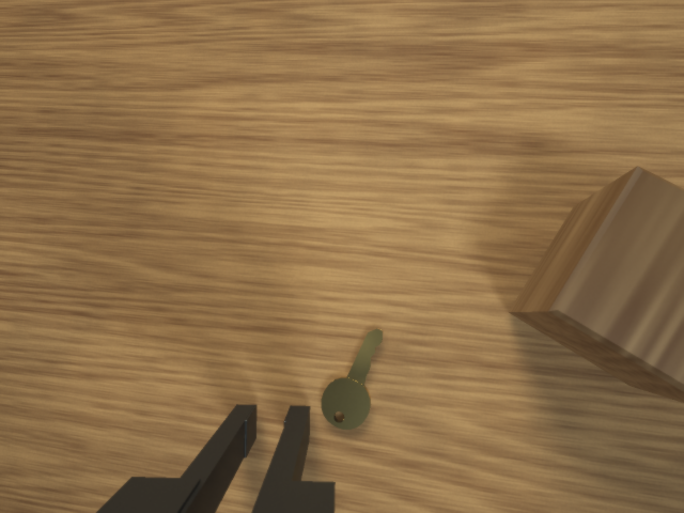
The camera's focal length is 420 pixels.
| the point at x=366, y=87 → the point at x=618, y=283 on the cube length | 12 centimeters. |
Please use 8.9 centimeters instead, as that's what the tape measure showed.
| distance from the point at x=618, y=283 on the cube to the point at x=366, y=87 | 8.9 centimeters. |
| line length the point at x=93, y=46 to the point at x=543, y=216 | 15.9 centimeters. |
